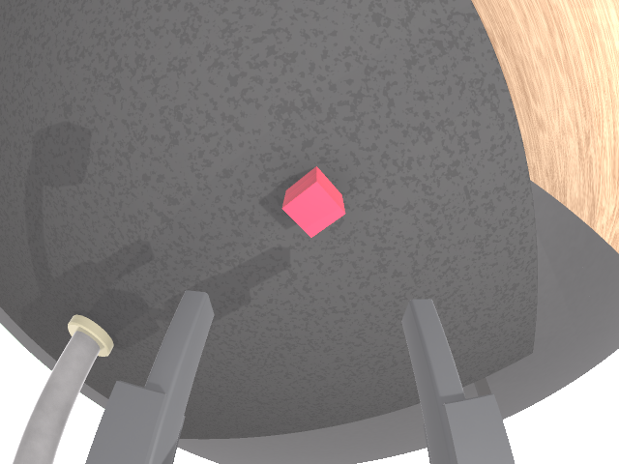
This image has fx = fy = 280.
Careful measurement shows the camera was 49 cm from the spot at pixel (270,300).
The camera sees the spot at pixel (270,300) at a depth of 49 cm.
